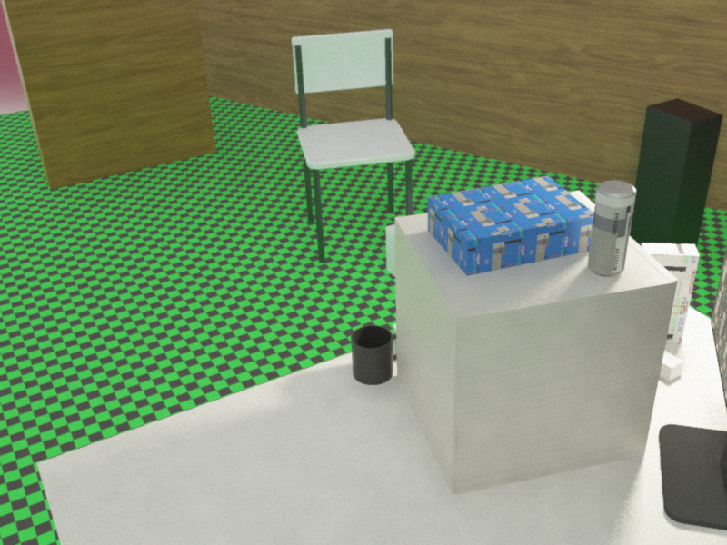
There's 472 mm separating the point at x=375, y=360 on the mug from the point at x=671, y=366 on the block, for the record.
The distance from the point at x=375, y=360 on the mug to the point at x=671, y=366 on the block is 472 mm.
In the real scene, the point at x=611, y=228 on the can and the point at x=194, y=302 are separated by 2064 mm, point to point.
